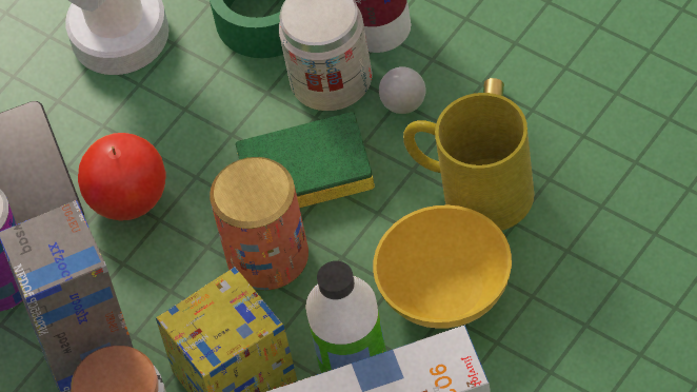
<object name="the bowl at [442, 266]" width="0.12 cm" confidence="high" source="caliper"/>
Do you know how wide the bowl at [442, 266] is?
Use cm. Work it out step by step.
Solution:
0.12 cm can't be right, so I'll go by the picture.
Depth ~ 258.1 cm
Edges: (373, 267), (511, 267)
Size in the image = 511 - 373 = 138 px
Focal length ~ 2970 px
Actual size = depth * size in the image / focal length = 258.1 * 138 / 2970 = 12.0 cm
